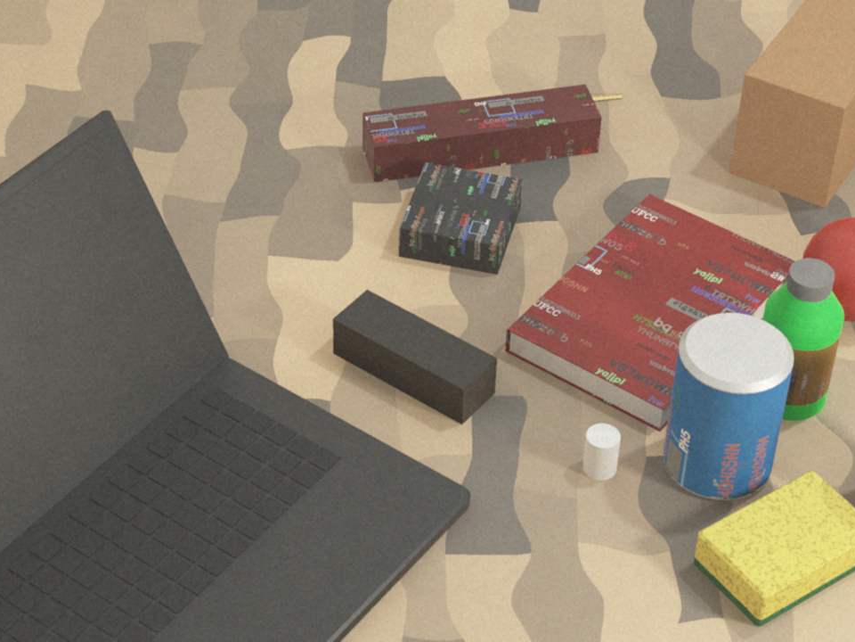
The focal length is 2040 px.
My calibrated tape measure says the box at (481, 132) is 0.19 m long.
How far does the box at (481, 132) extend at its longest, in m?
0.19 m
